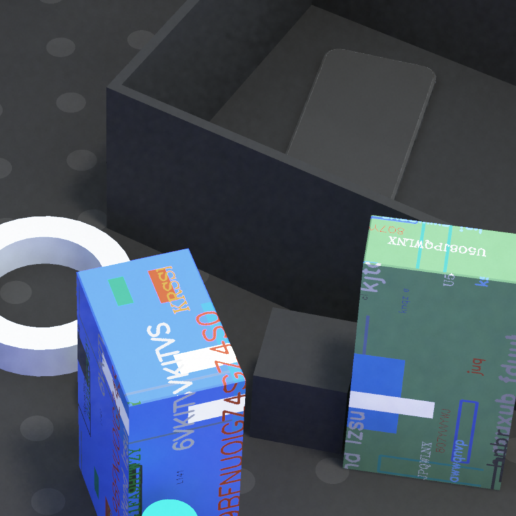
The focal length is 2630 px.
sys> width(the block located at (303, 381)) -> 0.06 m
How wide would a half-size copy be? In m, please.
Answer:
0.03 m.
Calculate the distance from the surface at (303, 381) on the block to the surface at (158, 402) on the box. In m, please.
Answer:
Approximately 0.19 m.
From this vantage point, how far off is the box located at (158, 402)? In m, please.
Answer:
Approximately 1.45 m.
